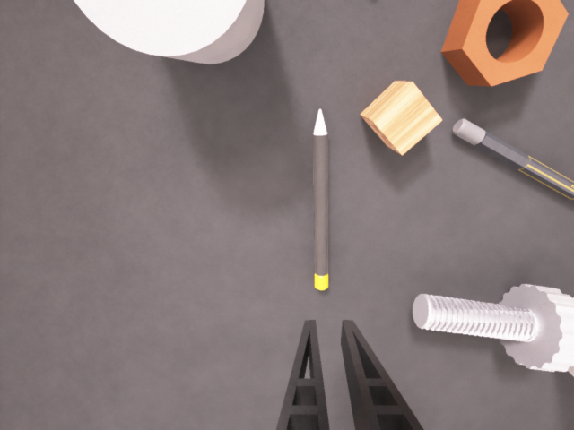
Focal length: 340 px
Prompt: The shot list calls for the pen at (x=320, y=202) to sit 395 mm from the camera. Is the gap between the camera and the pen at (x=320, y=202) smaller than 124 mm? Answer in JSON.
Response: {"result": false}

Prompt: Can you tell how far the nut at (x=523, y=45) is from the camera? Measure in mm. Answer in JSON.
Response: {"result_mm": 153}

